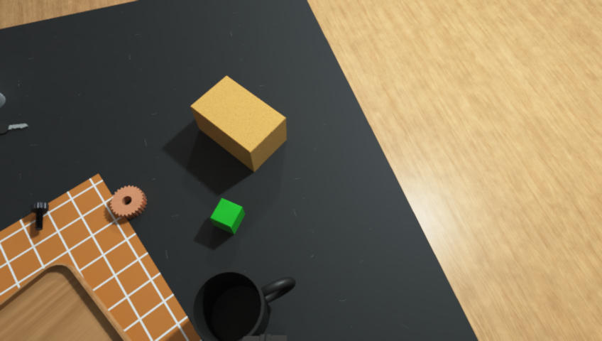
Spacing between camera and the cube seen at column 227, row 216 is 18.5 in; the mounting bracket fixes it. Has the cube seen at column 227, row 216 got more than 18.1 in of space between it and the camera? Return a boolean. True
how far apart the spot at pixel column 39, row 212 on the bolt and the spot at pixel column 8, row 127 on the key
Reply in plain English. I get 6.6 in.
